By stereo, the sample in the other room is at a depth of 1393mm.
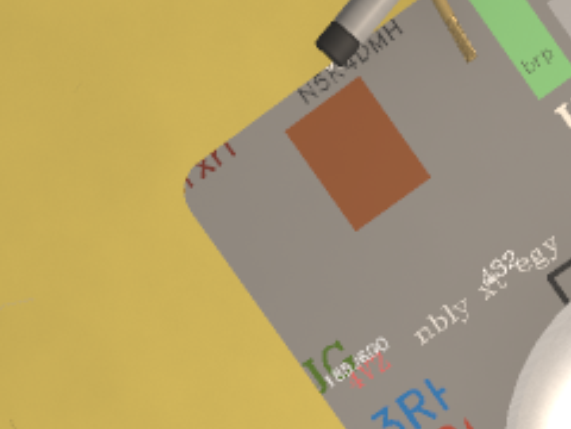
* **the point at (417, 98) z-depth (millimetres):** 251
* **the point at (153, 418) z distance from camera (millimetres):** 268
